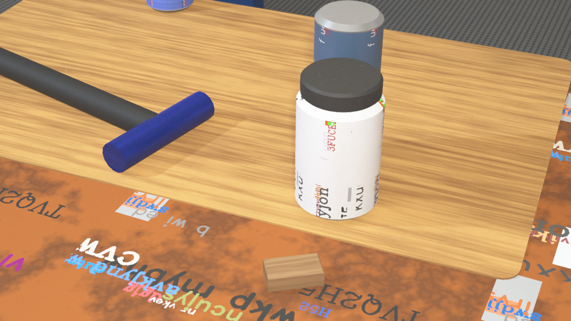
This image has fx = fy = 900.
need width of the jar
I'd say 2.5 in.
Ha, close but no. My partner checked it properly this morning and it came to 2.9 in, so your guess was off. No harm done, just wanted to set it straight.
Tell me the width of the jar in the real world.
That's given as 2.9 in.
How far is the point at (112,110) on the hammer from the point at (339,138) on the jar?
I get 11 in.
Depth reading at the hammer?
Depth: 35.8 in.
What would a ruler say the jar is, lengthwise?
5.6 in.
